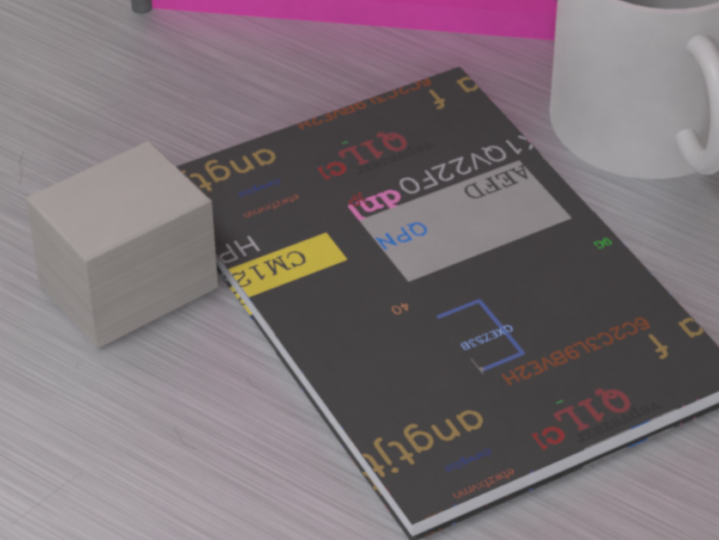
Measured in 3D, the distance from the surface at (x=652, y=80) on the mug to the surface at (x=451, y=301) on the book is 12.9cm.
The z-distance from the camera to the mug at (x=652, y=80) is 89.2cm.
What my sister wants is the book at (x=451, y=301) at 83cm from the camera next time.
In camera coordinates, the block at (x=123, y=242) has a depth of 83cm.
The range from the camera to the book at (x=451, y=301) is 86cm.
